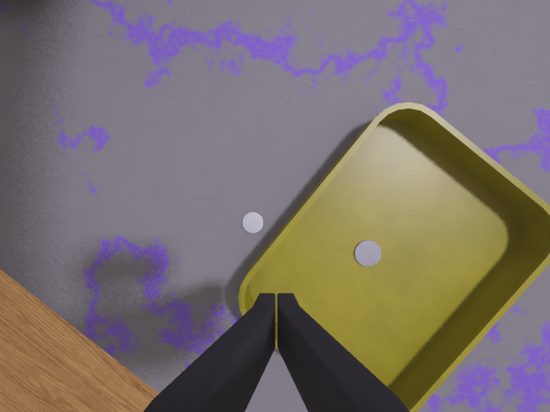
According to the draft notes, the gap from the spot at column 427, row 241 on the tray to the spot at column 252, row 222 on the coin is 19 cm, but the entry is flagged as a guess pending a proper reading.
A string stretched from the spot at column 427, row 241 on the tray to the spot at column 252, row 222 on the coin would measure 15.7 cm.
